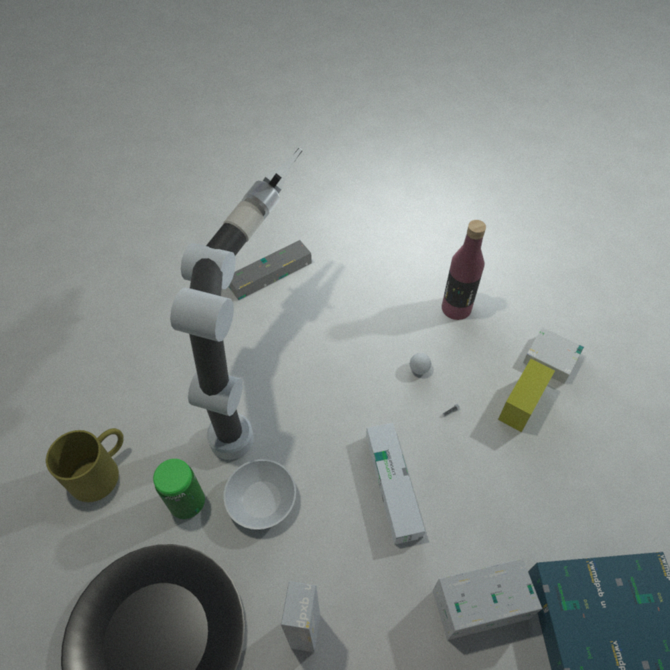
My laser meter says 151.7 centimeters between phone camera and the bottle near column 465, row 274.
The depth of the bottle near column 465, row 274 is 151.7 centimeters.
